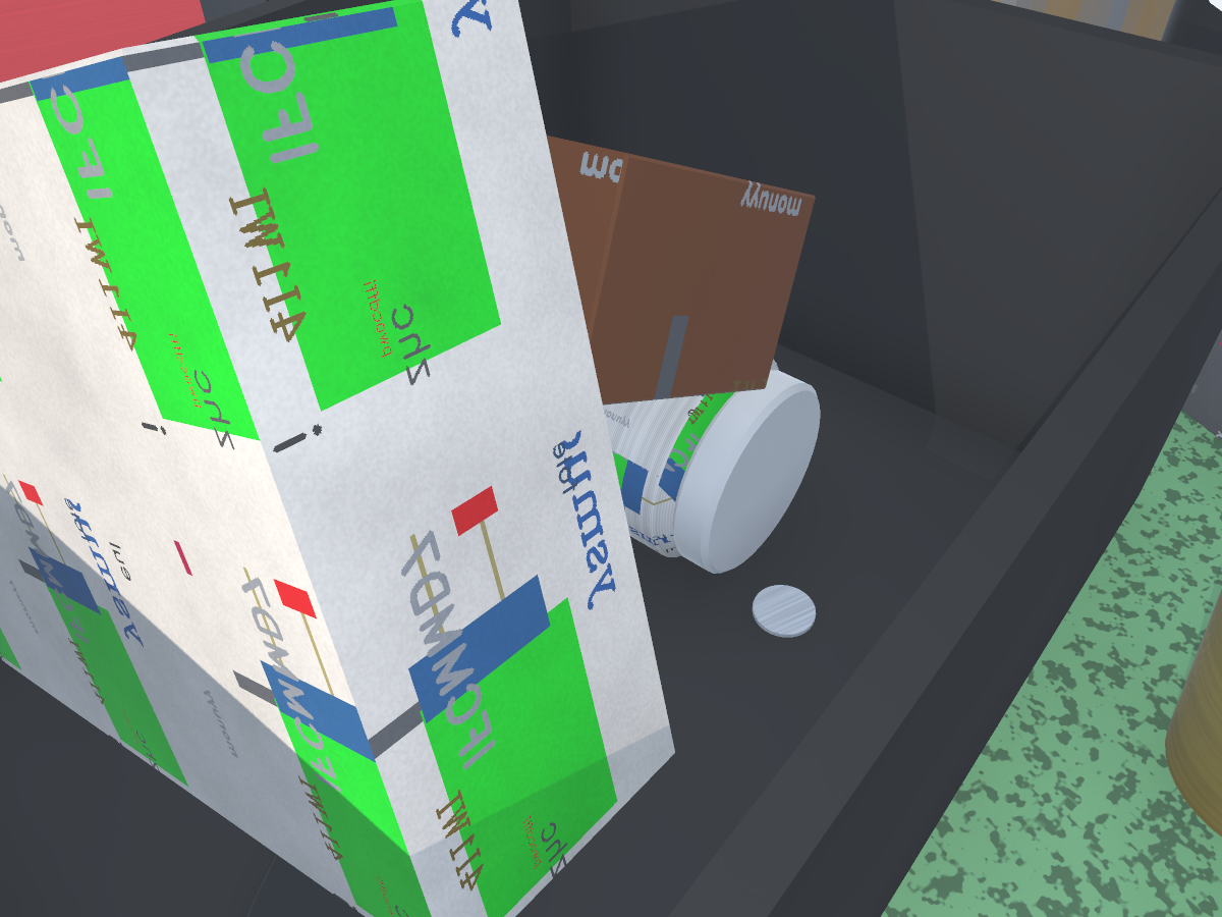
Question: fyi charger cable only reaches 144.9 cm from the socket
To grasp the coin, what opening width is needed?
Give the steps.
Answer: Distance ≈ 36.8 cm
Edge pixels: (753, 611), (815, 611)
Apparent span = 815 - 753 = 62 px
Focal length ≈ 1030 px
Actual span = distance · apparent span / focal length = 36.8 · 62 / 1030 = 2.2 cm
